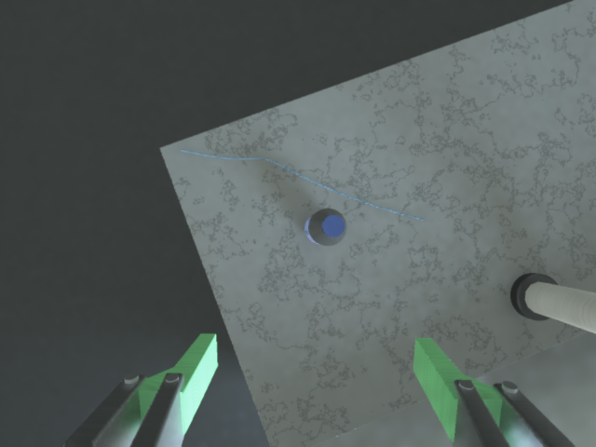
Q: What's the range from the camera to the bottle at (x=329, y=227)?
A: Around 41.9 cm.
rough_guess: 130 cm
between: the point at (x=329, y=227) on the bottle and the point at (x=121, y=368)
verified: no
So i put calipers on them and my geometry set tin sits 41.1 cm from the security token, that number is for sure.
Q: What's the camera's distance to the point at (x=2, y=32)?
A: I'd estimate 128.2 cm.
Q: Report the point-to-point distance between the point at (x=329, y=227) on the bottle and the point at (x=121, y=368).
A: Approximately 126.4 cm.
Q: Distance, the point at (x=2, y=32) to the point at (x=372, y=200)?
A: Close to 169 cm.
